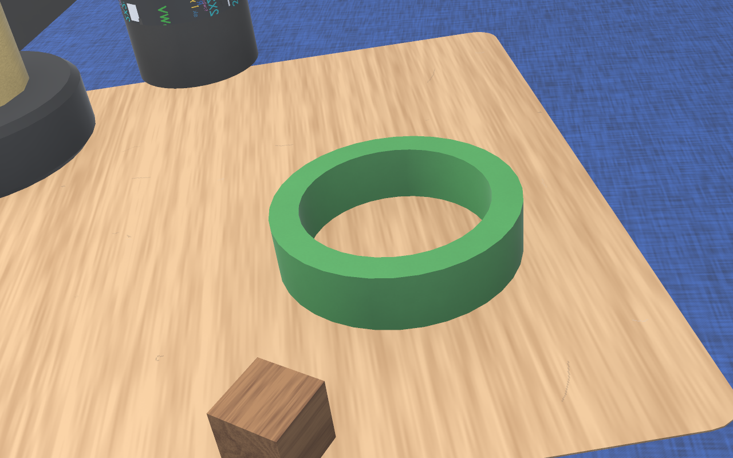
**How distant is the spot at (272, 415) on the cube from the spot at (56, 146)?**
24.2 cm

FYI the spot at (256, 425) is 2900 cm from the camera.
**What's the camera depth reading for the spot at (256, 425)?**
I think there's been a mix-up: it looks like 22.5 cm, not 2900 cm.

